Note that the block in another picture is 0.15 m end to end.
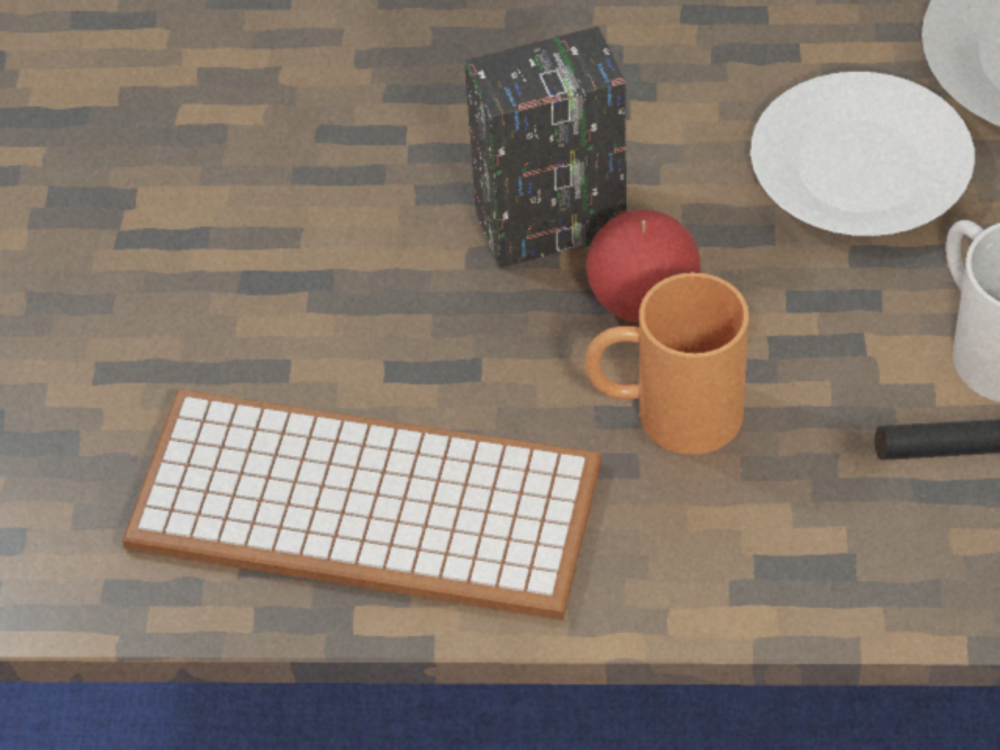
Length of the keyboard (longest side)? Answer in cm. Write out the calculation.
Depth ≈ 176.3 cm
Edges: (150, 466), (582, 536)
Apparent span = √((582 - 150)² + (536 - 466)²) = 438 px
Focal length ≈ 2620 px
Actual span = depth · apparent span / focal length = 176.3 · 438 / 2620 = 29.5 cm
